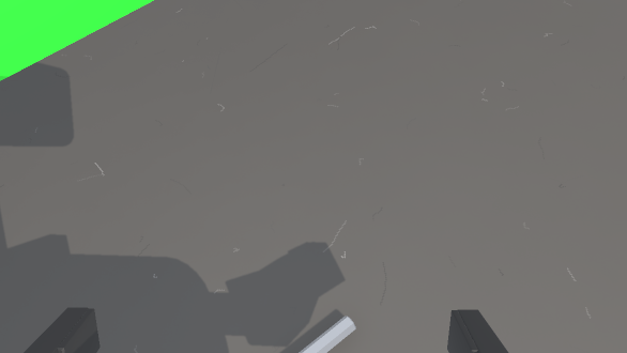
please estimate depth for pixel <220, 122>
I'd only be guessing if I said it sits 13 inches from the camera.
10 inches
